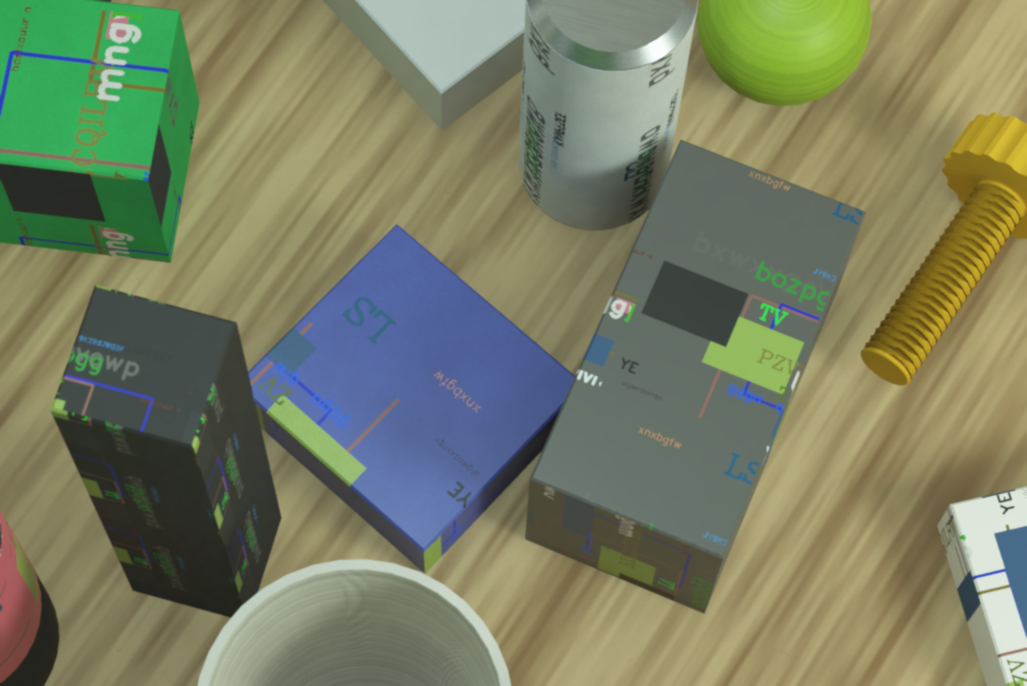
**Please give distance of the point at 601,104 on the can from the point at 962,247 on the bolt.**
14.6 centimeters

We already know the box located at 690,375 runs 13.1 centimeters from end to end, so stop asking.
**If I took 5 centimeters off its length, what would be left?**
8.1 centimeters

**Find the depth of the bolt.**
81.9 centimeters

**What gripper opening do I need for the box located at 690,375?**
6.1 centimeters

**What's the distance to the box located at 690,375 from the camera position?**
76.7 centimeters

